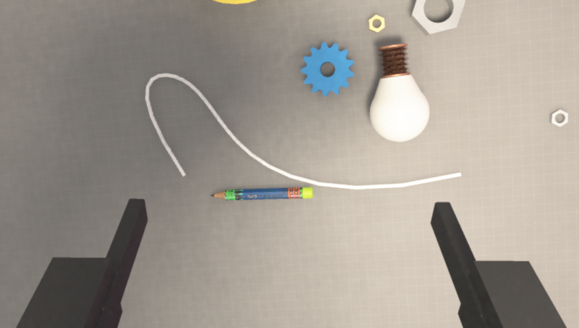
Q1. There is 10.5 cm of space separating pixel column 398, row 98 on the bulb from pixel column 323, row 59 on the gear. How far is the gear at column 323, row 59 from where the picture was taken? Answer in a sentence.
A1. The depth of the gear at column 323, row 59 is 60.5 cm.

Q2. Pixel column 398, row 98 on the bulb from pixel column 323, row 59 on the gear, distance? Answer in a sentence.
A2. The vector from pixel column 398, row 98 on the bulb to pixel column 323, row 59 on the gear has a length of 10.5 cm.

